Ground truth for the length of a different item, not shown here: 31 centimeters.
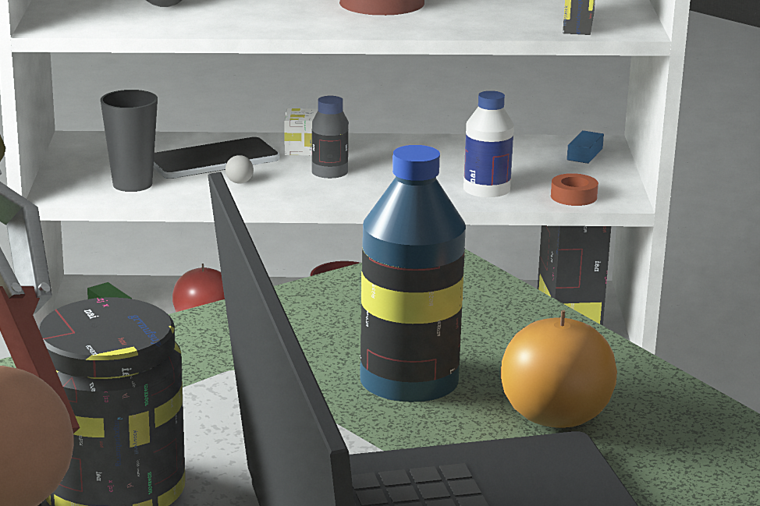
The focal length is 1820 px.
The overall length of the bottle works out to 17 centimeters.
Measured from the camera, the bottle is 117 centimeters away.
